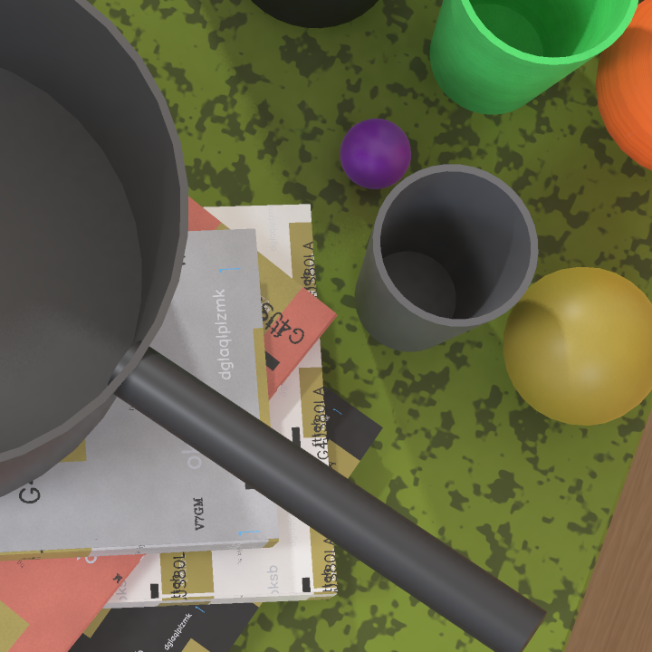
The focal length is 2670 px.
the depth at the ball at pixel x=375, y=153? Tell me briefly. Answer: Depth: 114 centimetres.
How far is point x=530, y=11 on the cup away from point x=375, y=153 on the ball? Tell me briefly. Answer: Estimated: 11 centimetres.
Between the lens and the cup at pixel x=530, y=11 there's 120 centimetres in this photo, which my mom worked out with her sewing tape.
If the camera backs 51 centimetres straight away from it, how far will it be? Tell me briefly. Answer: It works out to 171 centimetres.
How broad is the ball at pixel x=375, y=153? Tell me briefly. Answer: 3 centimetres wide.
